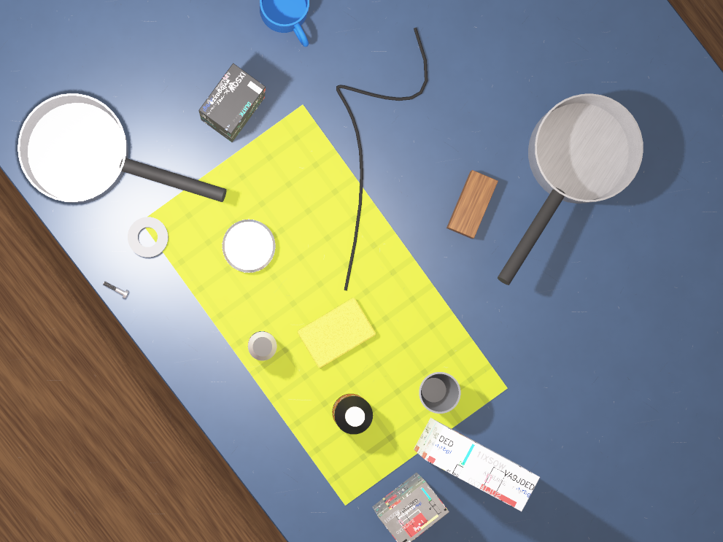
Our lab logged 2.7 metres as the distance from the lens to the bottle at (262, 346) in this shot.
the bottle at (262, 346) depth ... 2.7 metres
